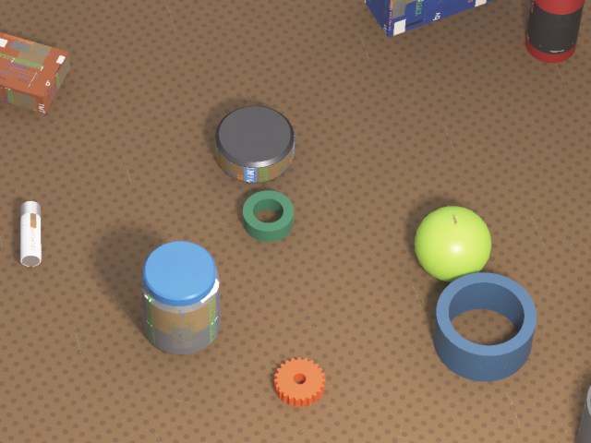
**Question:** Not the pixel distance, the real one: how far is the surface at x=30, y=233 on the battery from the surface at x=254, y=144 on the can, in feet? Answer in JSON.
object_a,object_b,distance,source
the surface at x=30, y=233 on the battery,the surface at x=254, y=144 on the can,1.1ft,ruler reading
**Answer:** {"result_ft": 1.1}

